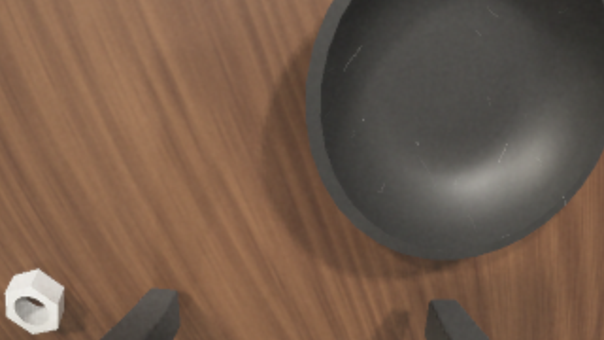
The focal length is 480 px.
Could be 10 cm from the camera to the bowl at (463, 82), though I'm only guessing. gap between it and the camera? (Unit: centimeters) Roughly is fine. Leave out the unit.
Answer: 12
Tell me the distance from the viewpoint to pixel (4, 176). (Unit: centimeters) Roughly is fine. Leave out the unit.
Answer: 11
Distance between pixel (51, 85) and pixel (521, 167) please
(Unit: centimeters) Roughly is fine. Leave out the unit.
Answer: 12
